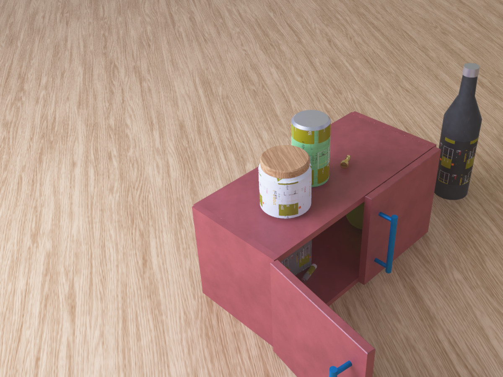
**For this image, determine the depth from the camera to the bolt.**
around 1.118 metres

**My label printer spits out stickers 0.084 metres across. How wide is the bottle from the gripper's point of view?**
around 0.075 metres

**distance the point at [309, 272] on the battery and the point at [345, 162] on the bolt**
around 0.221 metres

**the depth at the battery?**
around 1.175 metres

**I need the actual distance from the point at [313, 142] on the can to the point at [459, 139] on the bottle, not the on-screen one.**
around 0.414 metres

